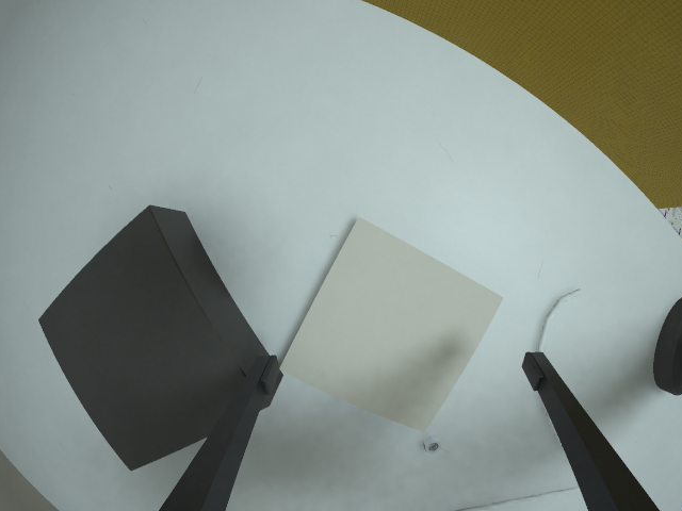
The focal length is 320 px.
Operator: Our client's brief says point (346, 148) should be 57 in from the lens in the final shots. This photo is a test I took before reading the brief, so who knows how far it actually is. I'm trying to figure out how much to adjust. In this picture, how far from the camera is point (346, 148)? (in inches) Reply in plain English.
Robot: 6.3 in or so.
